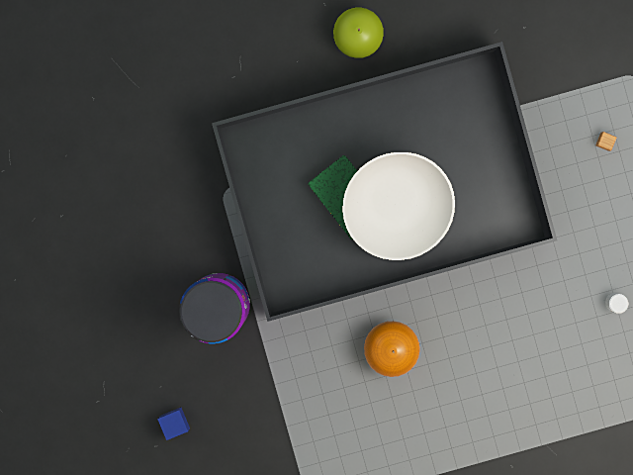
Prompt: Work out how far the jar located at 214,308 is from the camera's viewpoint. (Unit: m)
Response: 1.88 m

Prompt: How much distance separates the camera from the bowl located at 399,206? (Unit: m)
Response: 1.99 m

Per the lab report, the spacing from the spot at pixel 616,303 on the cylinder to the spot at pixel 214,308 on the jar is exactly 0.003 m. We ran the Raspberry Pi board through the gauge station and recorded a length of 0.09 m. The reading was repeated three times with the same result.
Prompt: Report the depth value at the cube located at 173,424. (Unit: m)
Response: 2 m

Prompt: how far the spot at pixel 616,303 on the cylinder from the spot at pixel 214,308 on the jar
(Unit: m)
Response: That 0.003 m doesn't fit this picture. I'd estimate 0.53 m.

